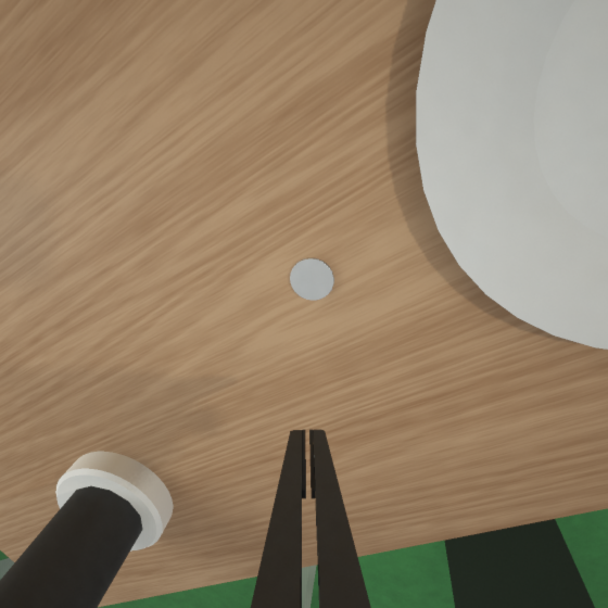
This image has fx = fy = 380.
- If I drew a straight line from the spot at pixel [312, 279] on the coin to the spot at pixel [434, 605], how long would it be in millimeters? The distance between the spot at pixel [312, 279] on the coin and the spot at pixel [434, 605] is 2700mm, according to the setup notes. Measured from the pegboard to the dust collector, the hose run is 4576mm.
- 2700mm
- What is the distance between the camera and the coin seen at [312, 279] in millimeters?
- About 250mm
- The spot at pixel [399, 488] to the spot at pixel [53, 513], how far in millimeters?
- About 380mm
